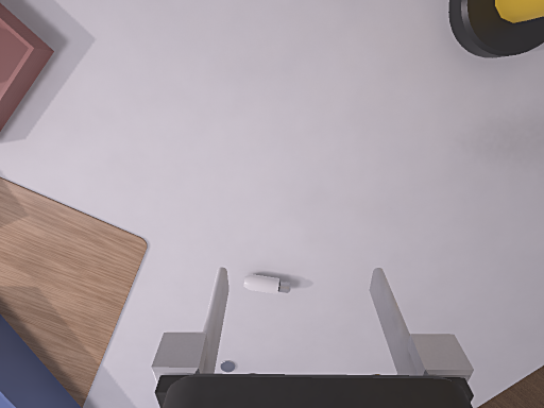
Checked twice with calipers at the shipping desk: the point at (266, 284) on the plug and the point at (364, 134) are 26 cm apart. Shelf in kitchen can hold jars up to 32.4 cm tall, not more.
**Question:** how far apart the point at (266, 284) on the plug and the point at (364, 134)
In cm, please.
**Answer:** 26

